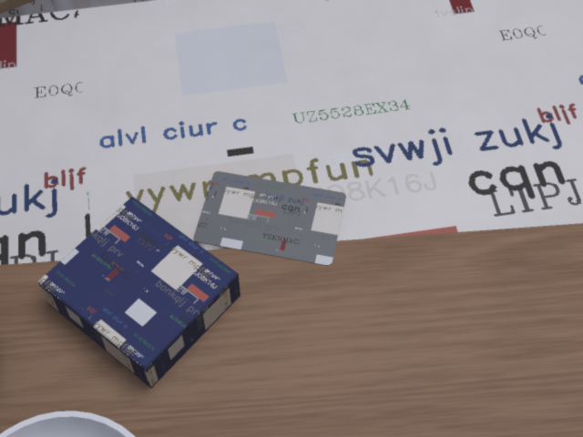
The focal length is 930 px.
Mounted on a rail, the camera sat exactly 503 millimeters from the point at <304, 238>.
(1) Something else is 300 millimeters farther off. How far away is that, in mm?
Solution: 803 millimeters
